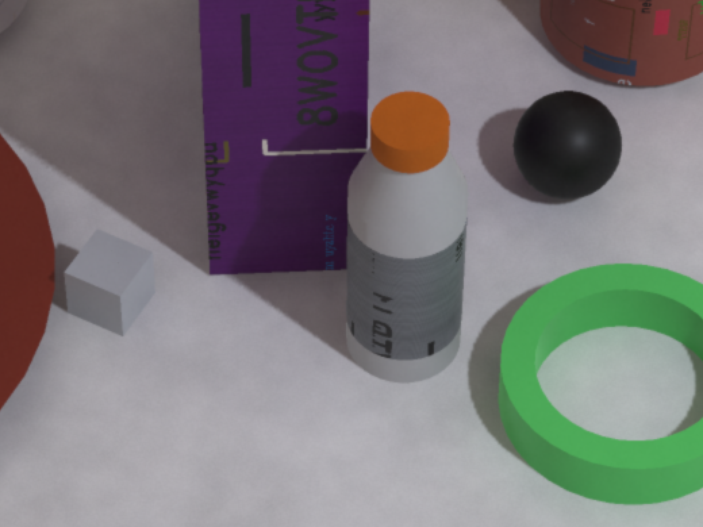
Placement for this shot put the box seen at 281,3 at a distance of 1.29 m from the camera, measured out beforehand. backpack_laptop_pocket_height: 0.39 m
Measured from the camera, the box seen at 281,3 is 1.29 m away.
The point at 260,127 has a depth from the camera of 1.34 m.
